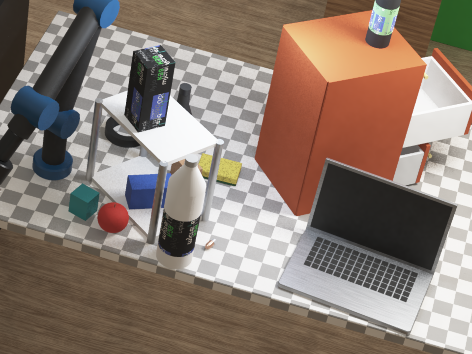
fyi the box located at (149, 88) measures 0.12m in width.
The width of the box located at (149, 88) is 0.12m.
